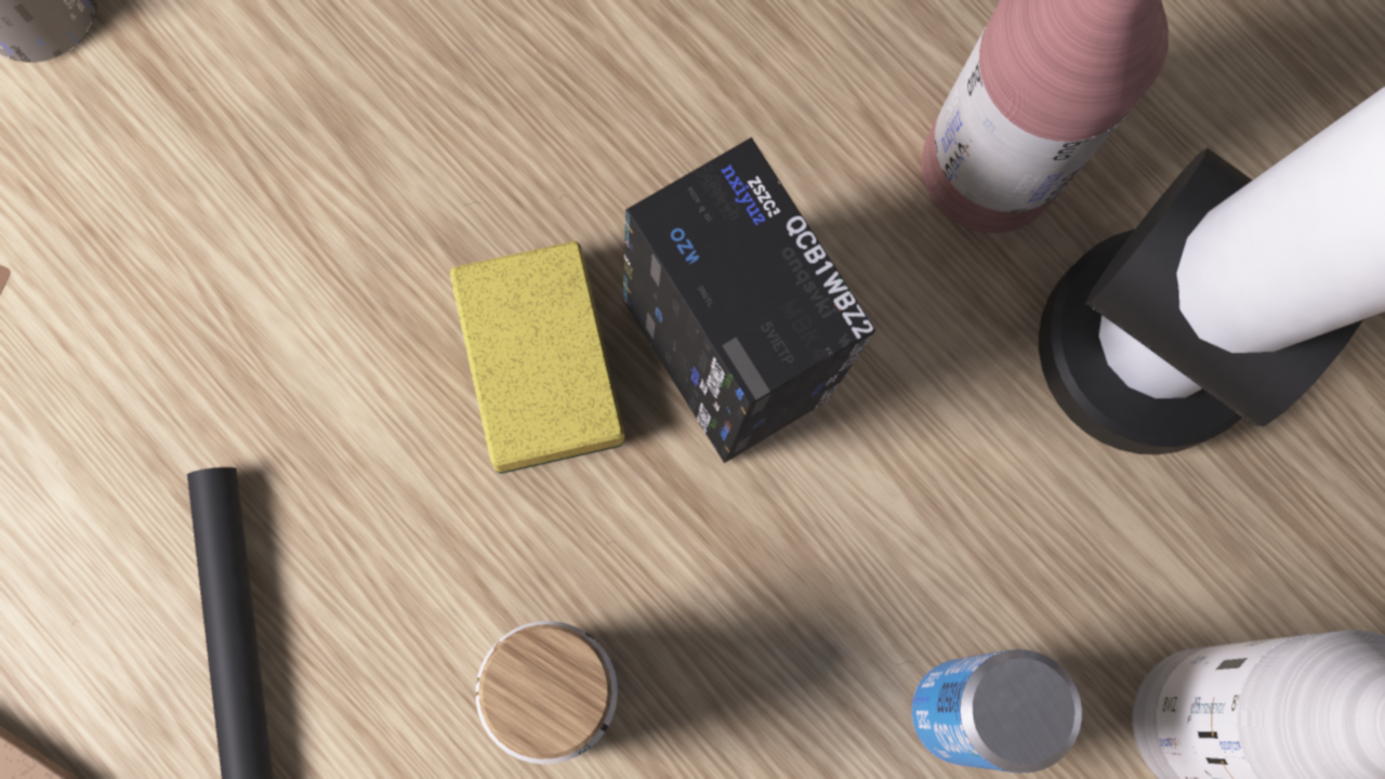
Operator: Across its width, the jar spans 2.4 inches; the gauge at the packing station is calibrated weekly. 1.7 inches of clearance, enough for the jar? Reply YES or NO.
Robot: NO
